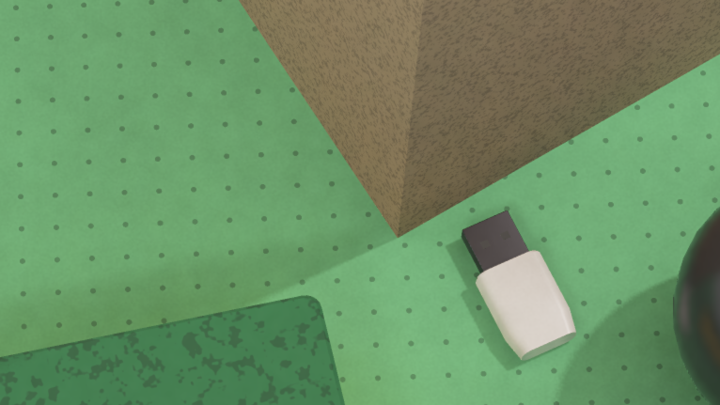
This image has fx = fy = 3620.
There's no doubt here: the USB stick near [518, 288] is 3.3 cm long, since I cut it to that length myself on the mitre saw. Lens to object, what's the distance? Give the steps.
Real span: about 3.3 cm (as stated)
Edge pixels: (483, 221), (550, 349)
Span in the image = sqrt((550 - 483)^2 + (349 - 221)^2) = 144 px
Depth = focal length * real span / span in the image = 3620 * 3.3 / 144 = 83.0 cm
